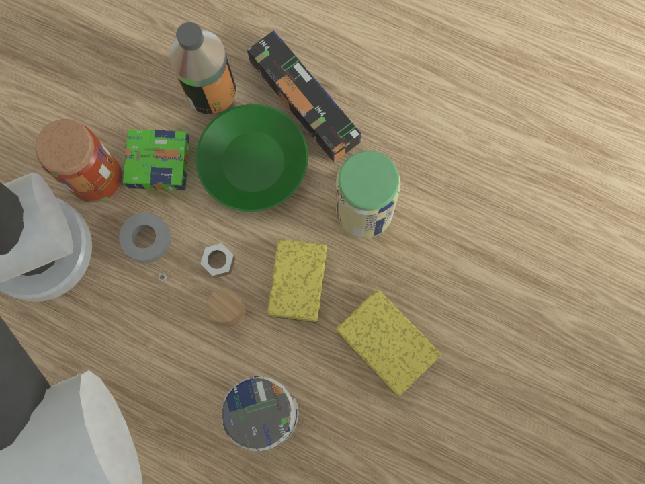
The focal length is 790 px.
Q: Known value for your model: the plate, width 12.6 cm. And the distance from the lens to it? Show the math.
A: True size ≈ 12.6 cm (as stated)
Edge pixels: (195, 157), (308, 157)
Size in pixels = 308 − 195 = 113 px
Depth = focal length × true size / size in pixels = 790 × 12.6 / 113 = 88.1 cm
